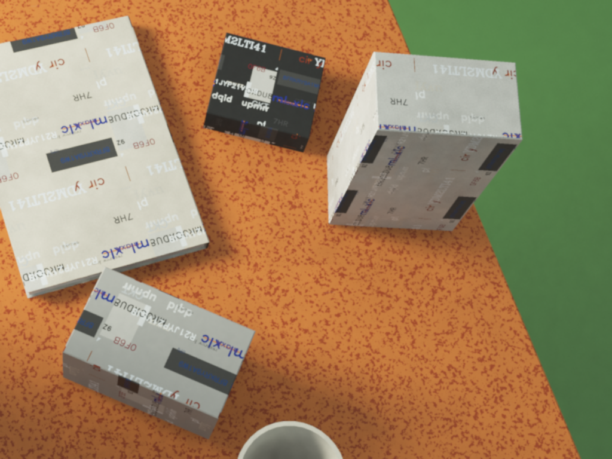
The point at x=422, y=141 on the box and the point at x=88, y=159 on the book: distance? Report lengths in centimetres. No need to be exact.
27 cm.
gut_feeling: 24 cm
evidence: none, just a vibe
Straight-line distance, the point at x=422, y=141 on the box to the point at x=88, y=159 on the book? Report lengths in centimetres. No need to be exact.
27 cm.
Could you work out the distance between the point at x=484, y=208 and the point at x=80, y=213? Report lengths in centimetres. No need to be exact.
109 cm.
